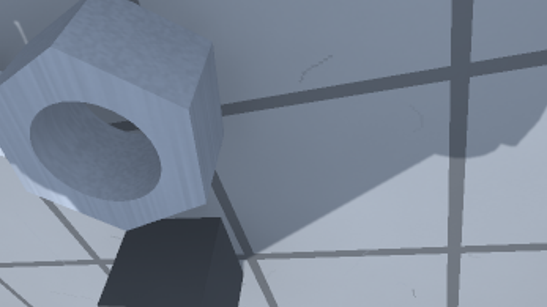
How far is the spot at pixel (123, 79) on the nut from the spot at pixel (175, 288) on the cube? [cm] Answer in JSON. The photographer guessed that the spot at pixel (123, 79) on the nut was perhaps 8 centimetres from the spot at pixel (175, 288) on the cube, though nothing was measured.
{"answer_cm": 5.8}
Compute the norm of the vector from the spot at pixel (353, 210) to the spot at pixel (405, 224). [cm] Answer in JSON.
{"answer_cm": 1.3}
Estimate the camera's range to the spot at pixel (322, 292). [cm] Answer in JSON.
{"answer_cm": 14.1}
